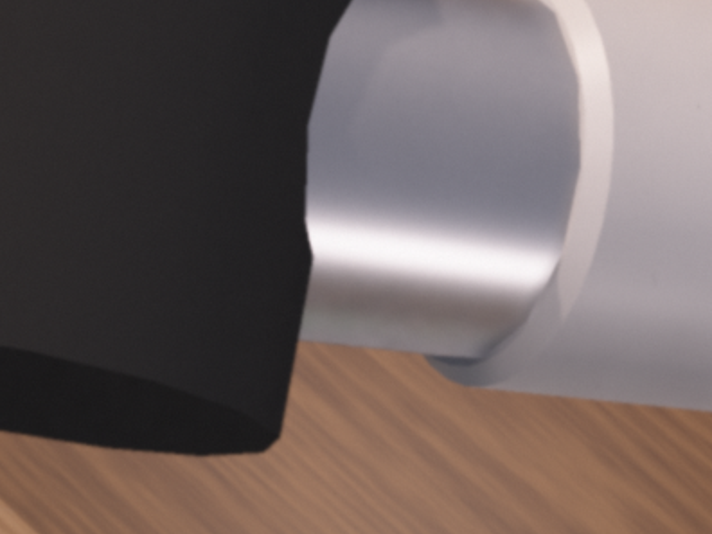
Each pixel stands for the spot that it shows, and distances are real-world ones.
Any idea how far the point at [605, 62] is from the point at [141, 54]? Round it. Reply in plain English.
3 in or so.

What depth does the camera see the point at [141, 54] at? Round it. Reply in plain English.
Somewhere near 17 in.

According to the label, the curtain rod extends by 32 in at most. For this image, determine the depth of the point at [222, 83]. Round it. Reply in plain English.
That's 17 in.

